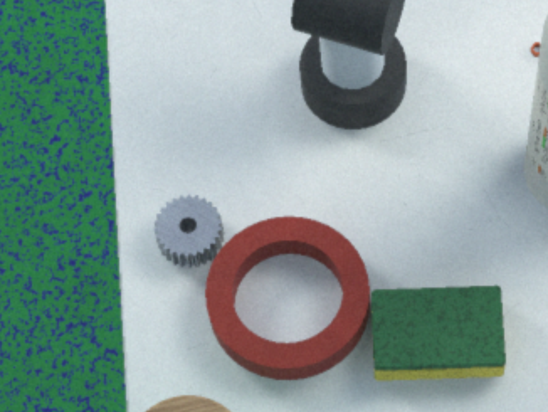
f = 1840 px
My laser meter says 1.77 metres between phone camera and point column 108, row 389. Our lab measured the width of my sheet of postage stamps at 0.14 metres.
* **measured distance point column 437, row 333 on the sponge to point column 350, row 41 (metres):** 0.16
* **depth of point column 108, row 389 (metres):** 1.77
